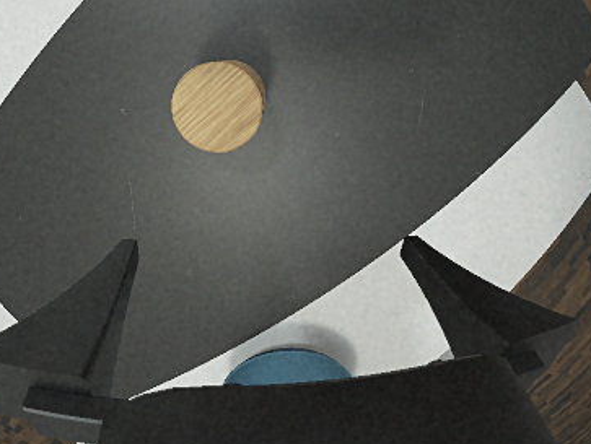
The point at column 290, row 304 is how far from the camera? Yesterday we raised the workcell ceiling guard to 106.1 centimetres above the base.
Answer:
roughly 33.7 centimetres
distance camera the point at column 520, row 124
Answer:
roughly 28.1 centimetres
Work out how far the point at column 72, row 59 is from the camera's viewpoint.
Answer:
roughly 24.1 centimetres
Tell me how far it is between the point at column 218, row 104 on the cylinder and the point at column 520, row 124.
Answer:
roughly 24.3 centimetres
